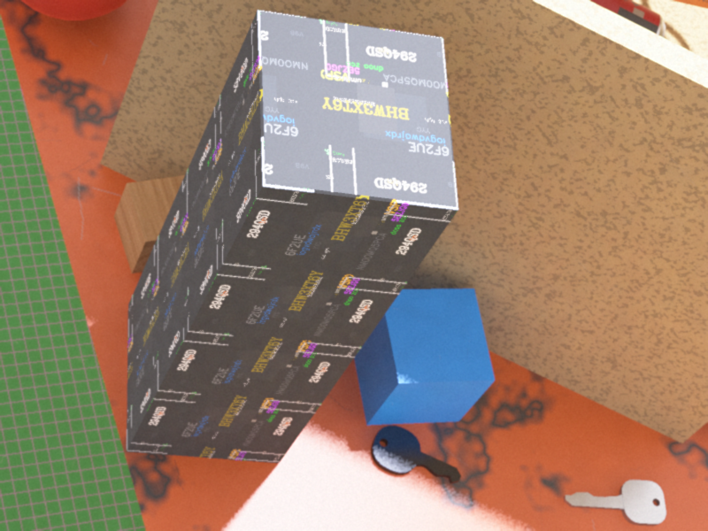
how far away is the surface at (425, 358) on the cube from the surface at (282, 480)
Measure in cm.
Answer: 8 centimetres
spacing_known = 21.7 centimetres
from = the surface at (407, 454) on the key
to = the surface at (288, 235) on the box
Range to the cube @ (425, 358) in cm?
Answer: 77.3 centimetres
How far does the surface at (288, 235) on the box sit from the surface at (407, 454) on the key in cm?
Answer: 21.7 centimetres
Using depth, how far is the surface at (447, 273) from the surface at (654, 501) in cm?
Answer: 14.4 centimetres
